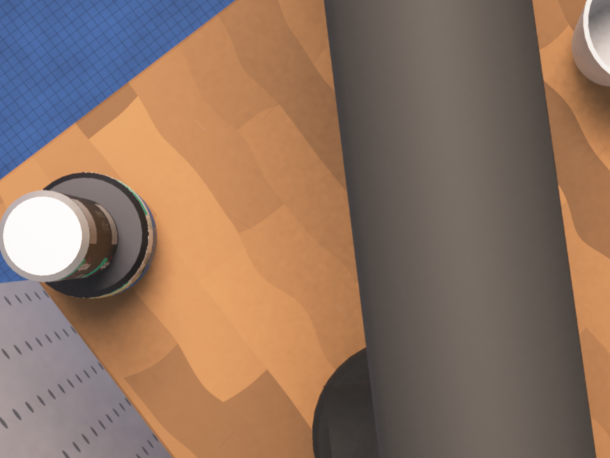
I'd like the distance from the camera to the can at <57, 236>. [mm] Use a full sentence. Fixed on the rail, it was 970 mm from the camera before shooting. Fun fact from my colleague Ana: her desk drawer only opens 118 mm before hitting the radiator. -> Measured from the camera, the can at <57, 236> is 970 mm away.
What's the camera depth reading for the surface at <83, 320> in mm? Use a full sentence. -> In camera coordinates, the surface at <83, 320> has a depth of 1220 mm.
